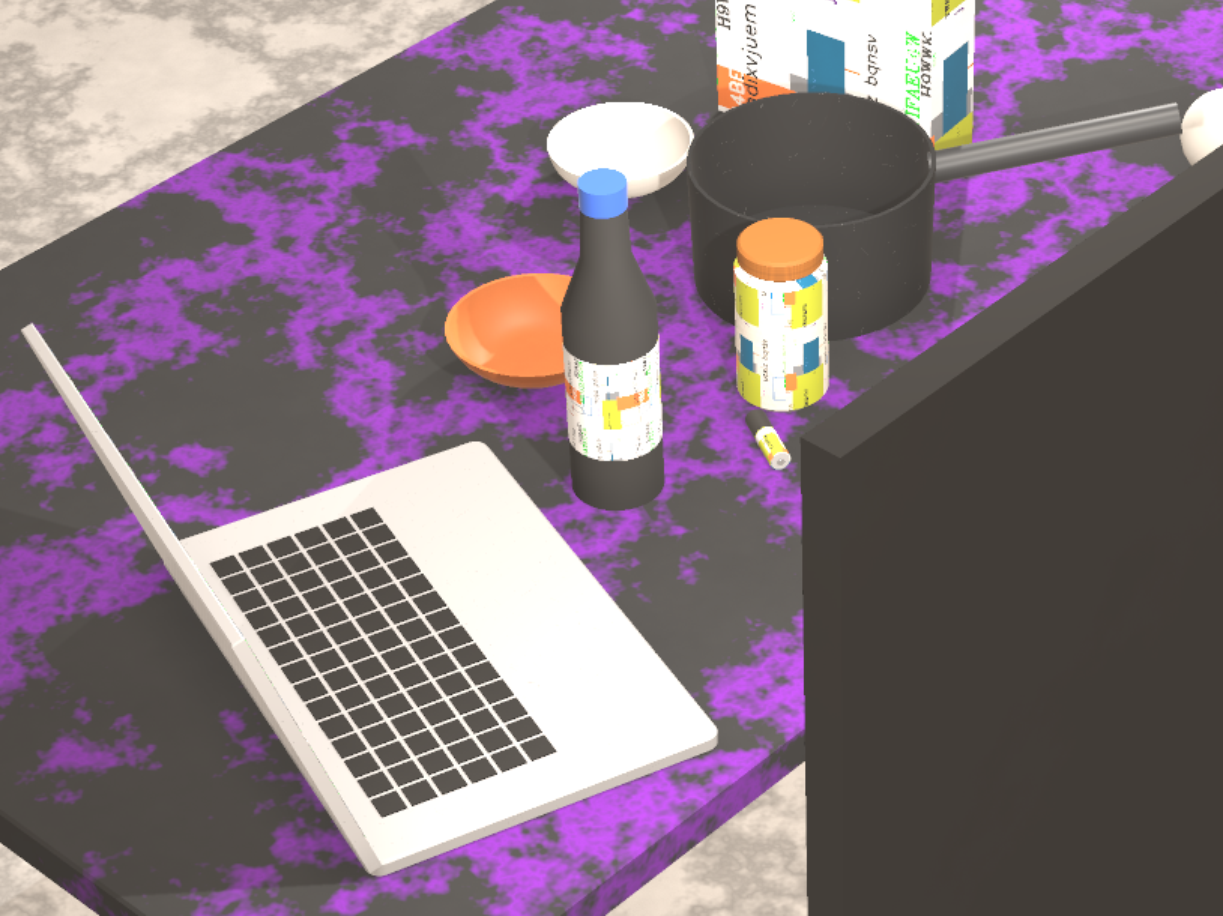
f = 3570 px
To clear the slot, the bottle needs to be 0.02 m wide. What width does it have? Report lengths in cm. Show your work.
Distance: about 220.7 cm
Edges: (562, 341), (656, 337)
Apparent span = sqrt((656 - 562)^2 + (341 - 337)^2) = 94 px
Physical span = distance * apparent span / focal length = 220.7 * 94 / 3570 = 5.8 cm
